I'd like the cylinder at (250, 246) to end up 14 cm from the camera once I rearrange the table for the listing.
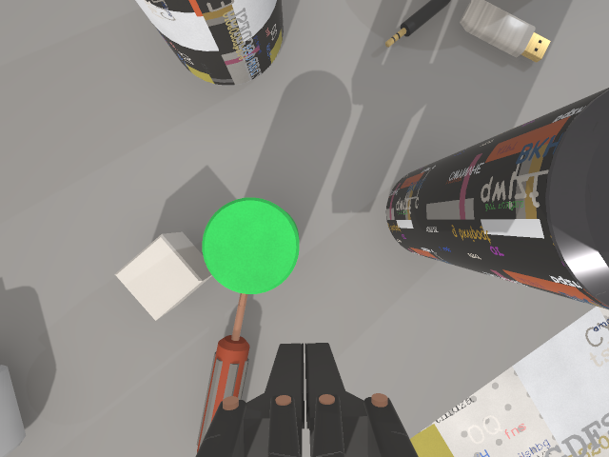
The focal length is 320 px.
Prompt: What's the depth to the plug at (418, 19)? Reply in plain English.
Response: Looks like 18.7 cm.

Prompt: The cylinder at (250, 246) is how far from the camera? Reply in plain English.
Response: Roughly 13.6 cm.

